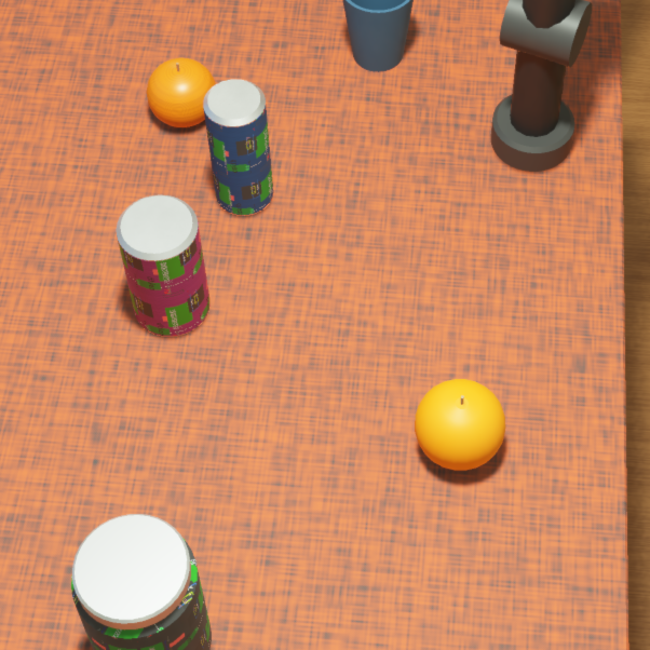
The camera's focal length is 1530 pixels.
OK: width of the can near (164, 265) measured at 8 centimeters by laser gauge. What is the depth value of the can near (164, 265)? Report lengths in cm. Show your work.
Real size = 8.0 cm, as given
Opposite edges: (125, 273), (203, 258)
Apparent size = √((203 - 125)² + (273 - 258)²) = 79 px
Depth = focal length × real size / apparent size = 1530 × 8.0 / 79 = 154.9 cm
